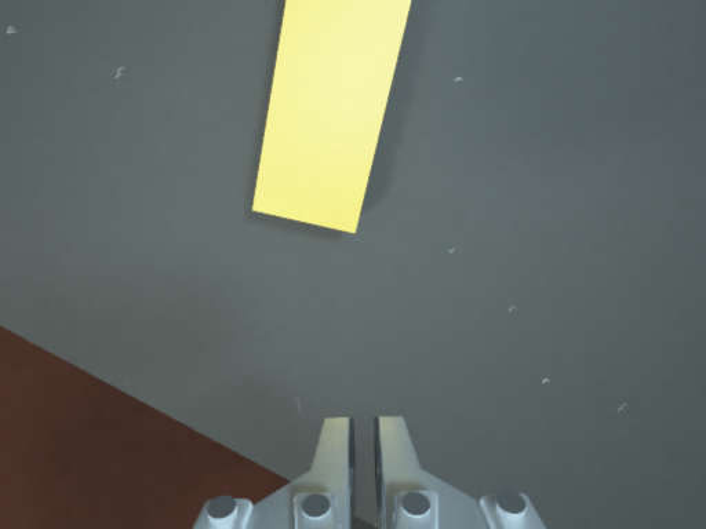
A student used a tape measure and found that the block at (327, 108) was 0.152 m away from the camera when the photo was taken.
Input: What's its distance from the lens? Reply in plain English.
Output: In camera coordinates, the block at (327, 108) has a depth of 0.152 m.
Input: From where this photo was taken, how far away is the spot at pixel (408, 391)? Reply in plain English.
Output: The distance from the camera to the spot at pixel (408, 391) is 0.21 m.
